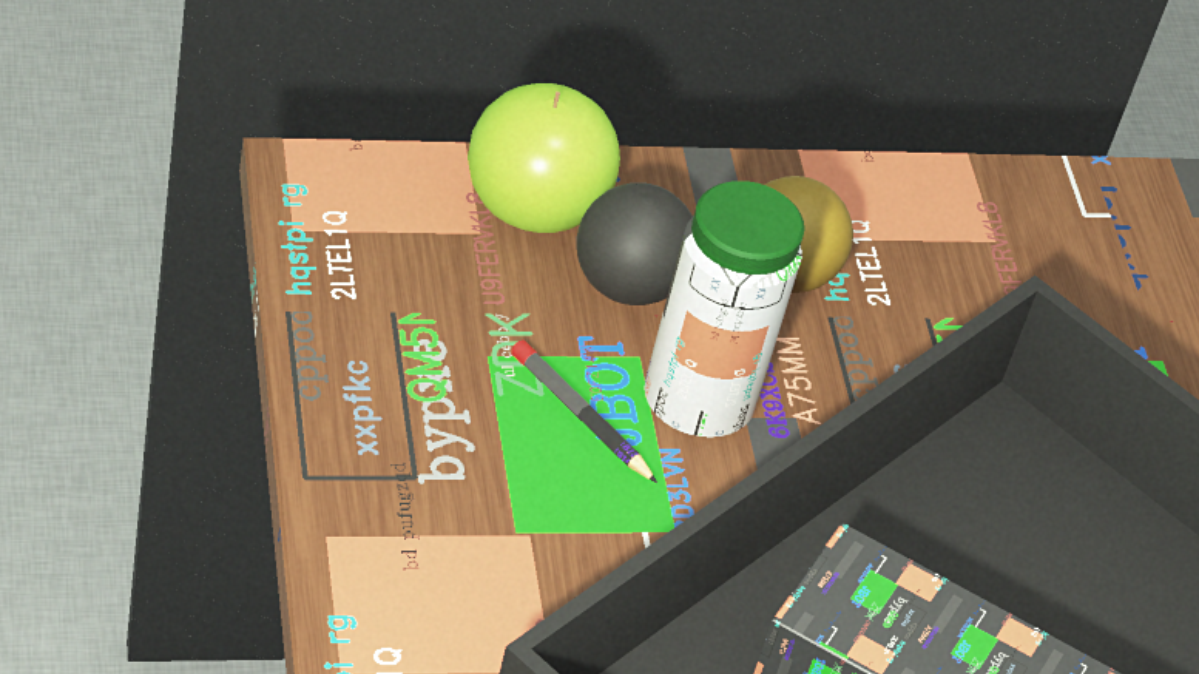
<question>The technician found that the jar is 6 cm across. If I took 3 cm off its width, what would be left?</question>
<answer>3 cm</answer>
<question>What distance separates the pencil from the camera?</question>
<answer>about 164 cm</answer>
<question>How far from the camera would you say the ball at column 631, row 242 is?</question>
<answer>about 166 cm</answer>
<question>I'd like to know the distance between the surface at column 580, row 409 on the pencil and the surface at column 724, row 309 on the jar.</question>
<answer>about 11 cm</answer>
